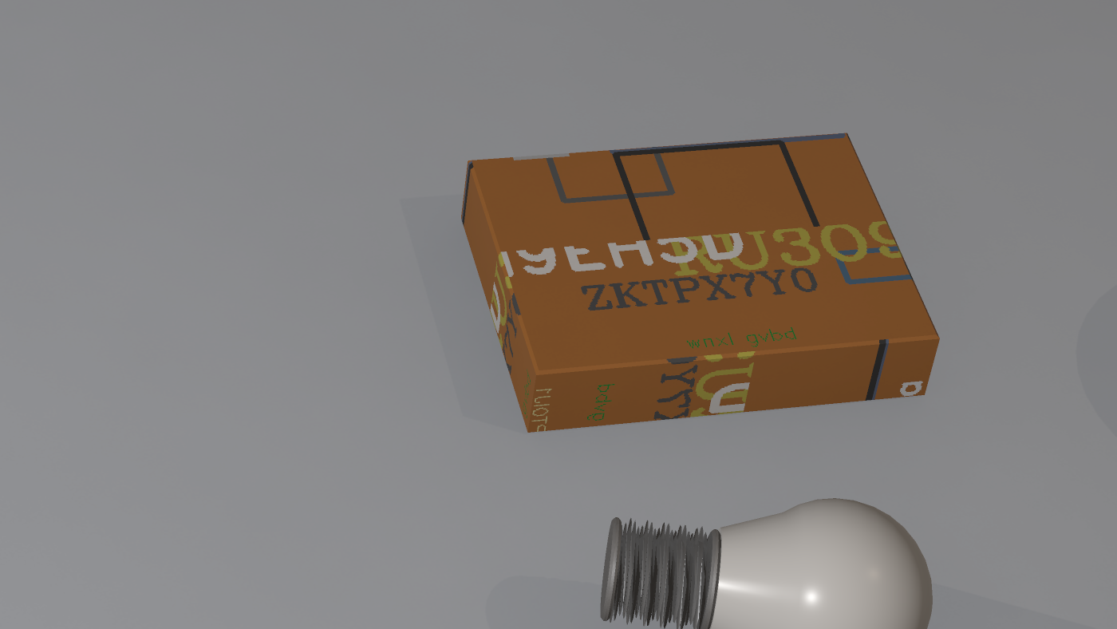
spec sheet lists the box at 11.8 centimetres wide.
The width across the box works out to 11.8 centimetres.
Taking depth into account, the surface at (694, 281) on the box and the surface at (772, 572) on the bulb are 12.2 centimetres apart.
